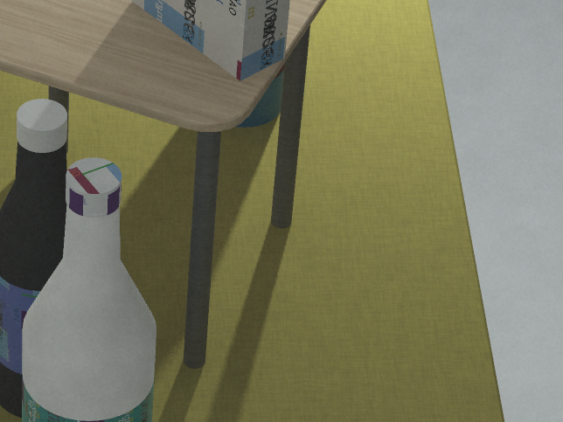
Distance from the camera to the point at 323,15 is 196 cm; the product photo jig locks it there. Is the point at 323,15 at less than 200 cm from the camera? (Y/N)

Y.

